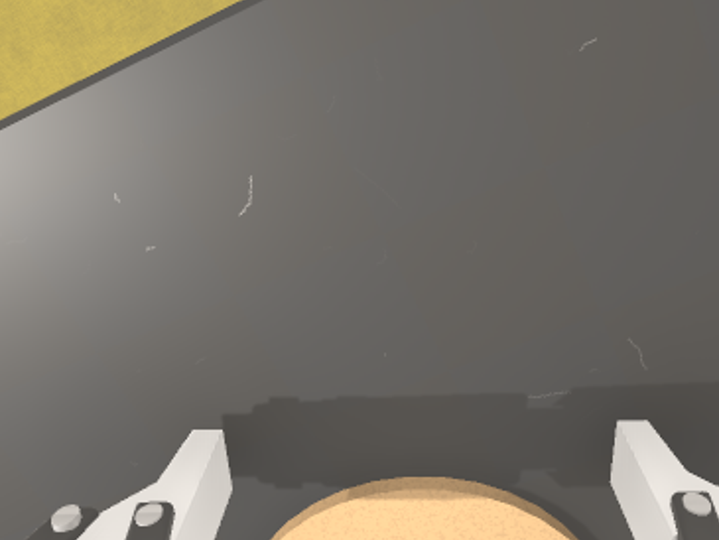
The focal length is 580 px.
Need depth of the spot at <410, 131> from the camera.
About 0.11 metres.
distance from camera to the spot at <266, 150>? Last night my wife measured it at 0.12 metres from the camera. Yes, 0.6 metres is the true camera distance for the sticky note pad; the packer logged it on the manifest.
0.12 metres.
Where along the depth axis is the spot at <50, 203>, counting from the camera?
About 0.129 metres.
